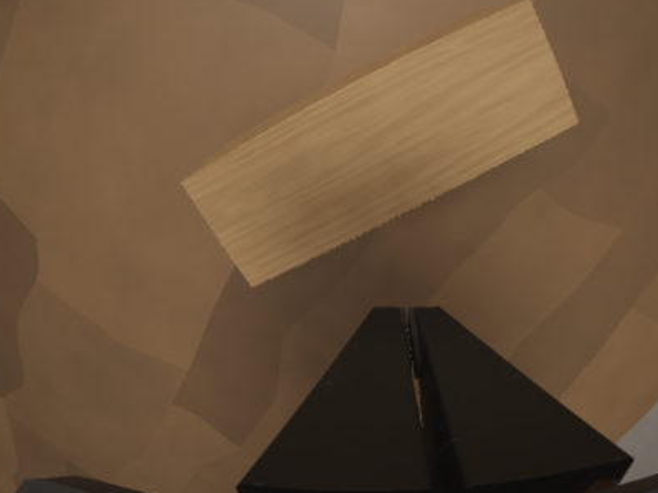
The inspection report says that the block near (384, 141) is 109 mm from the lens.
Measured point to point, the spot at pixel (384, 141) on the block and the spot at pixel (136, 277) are 145 mm apart.
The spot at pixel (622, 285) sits 188 mm from the camera.
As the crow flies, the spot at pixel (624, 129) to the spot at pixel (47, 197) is 269 mm.
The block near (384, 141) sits 109 mm from the camera.
